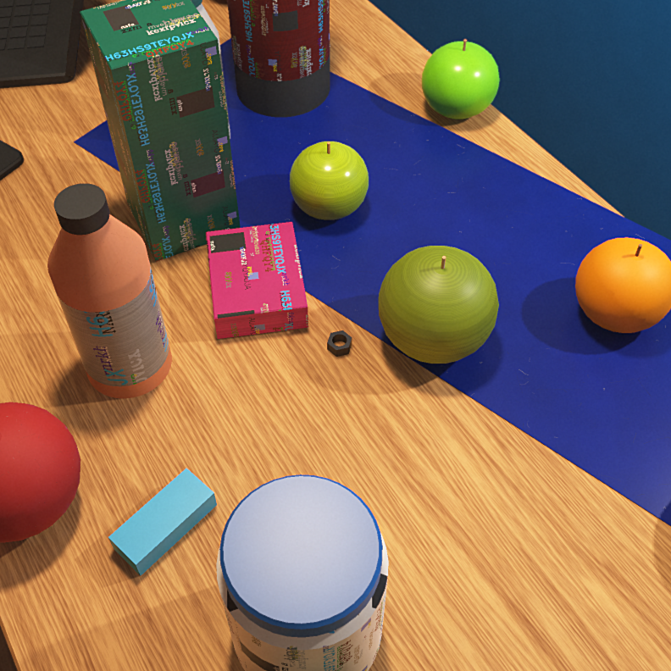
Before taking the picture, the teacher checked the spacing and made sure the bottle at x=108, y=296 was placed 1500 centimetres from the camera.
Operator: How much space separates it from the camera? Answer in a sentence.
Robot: Roughly 54 centimetres. The 1500 centimetres figure must have the wrong number or unit.
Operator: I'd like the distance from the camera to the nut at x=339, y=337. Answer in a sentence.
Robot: Its depth is about 65.3 centimetres.
